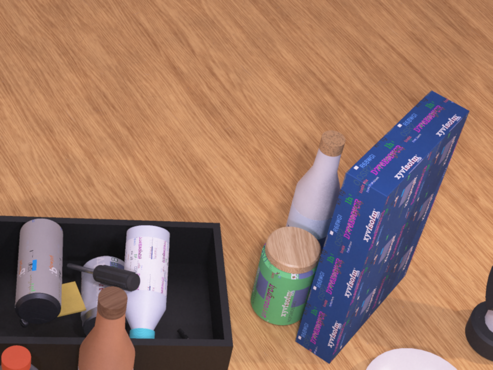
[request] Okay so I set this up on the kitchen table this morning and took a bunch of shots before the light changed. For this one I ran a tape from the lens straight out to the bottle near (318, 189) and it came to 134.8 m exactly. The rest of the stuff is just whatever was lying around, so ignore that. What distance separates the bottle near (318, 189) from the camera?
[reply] I think there's been a mix-up: it looks like 134.8 centimetres, not 134.8 m.
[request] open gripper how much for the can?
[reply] ~5.2 centimetres
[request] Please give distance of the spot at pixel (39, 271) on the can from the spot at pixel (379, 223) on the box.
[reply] ~40.2 centimetres
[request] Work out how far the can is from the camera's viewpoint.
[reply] ~125.6 centimetres
